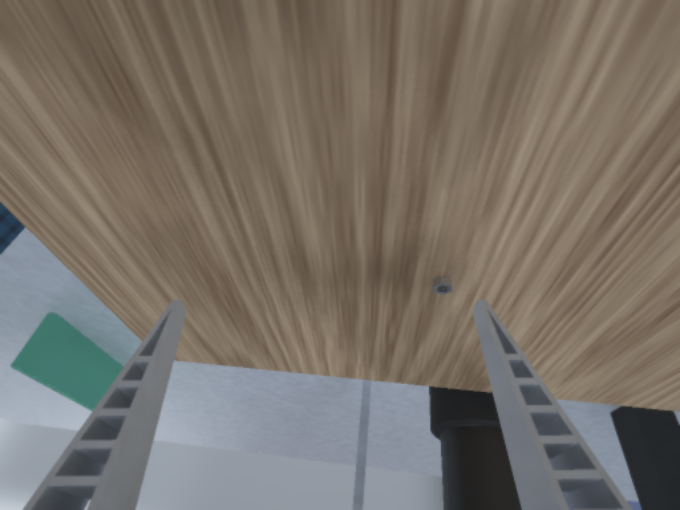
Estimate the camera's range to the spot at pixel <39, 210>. I'd estimate 19.6 centimeters.
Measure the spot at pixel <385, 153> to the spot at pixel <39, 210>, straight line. Roughly 18.7 centimeters.
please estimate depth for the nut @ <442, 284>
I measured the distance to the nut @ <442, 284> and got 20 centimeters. That's given as 20 centimeters.
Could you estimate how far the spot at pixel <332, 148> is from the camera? 14.7 centimeters.
